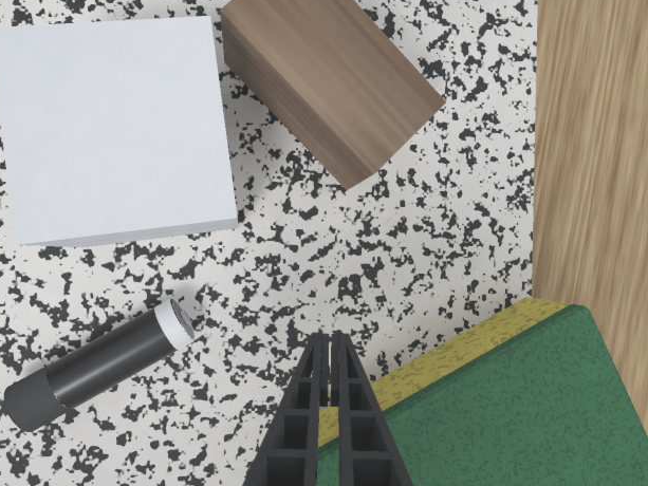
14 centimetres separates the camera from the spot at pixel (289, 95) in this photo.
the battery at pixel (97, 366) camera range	14 centimetres
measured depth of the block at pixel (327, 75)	13 centimetres
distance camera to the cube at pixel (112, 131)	11 centimetres
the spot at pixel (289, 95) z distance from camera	14 centimetres
